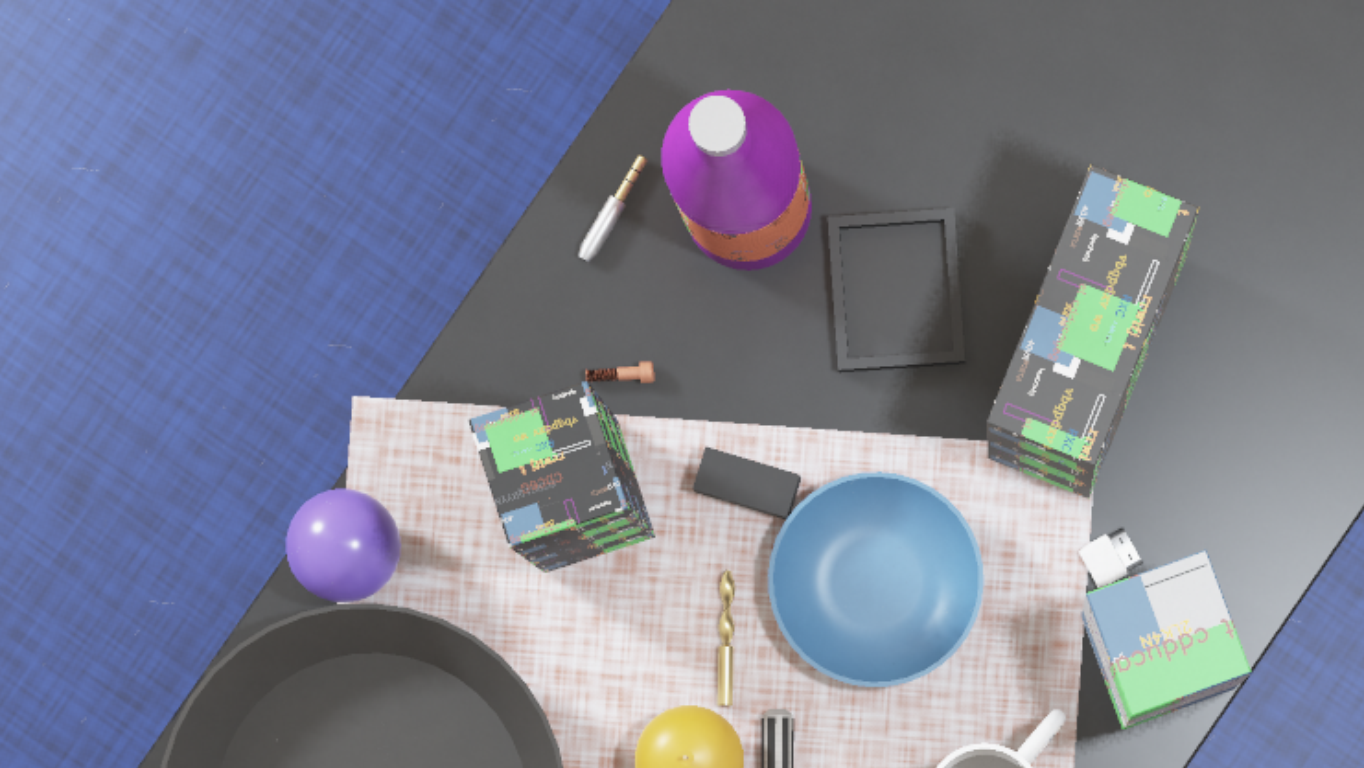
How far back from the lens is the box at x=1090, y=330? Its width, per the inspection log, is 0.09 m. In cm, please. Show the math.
True size ≈ 9.0 cm, as given
Endpoints: (1034, 309), (1145, 353)
Apparent size = sqrt((1145 - 1034)^2 + (353 - 309)^2) = 119 px
Focal length ≈ 4780 px
Distance from the camera = focal length * true size / apparent size = 4780 * 9.0 / 119 = 361.5 cm
